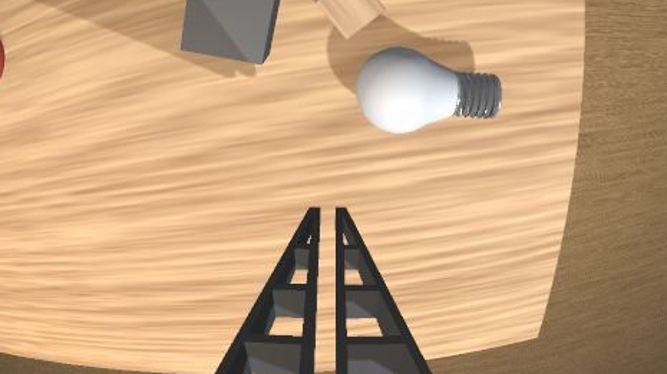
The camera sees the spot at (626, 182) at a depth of 132.6 cm.
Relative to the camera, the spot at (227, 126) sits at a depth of 25 cm.
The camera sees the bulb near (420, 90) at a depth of 19.3 cm.
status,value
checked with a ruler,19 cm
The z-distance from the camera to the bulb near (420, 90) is 19 cm.
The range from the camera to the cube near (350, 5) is 18.7 cm.
